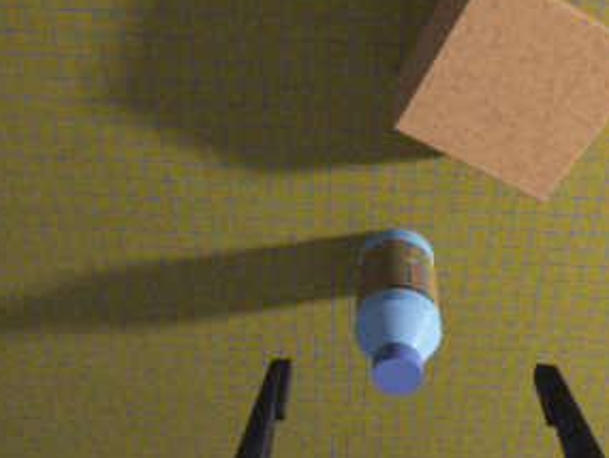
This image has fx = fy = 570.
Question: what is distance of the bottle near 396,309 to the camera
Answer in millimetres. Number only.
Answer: 348

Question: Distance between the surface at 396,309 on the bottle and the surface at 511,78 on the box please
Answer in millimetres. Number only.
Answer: 153

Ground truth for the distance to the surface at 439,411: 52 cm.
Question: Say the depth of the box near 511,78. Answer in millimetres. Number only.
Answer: 277

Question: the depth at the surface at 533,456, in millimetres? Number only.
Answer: 537

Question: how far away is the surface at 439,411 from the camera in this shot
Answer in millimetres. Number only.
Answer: 520

